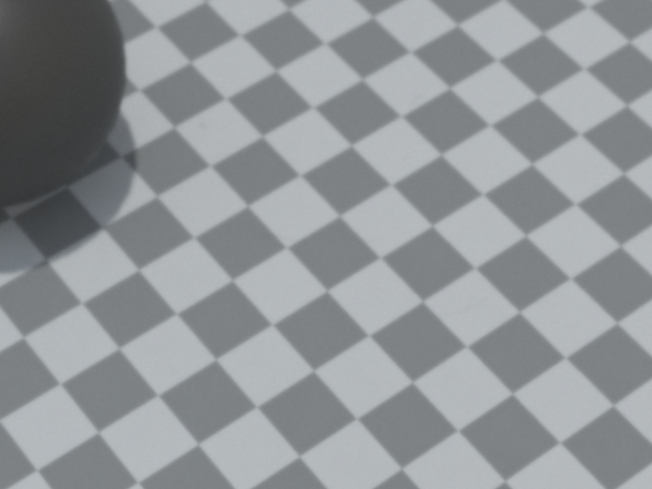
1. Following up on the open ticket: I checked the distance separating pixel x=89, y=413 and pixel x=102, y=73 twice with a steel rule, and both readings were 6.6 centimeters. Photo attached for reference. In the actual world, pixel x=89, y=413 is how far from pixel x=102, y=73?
6.6 centimeters
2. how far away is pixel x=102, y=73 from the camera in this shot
about 34.5 centimeters
